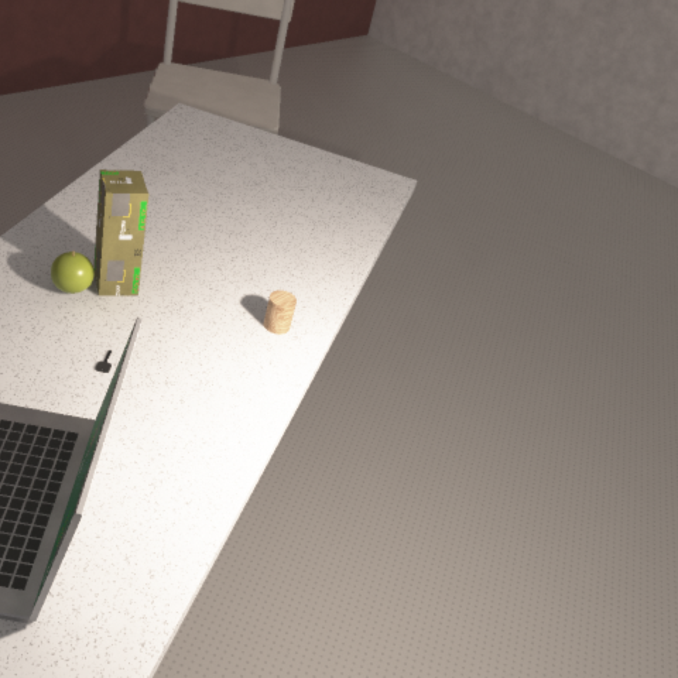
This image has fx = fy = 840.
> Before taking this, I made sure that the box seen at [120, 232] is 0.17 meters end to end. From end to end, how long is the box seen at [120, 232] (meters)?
0.17
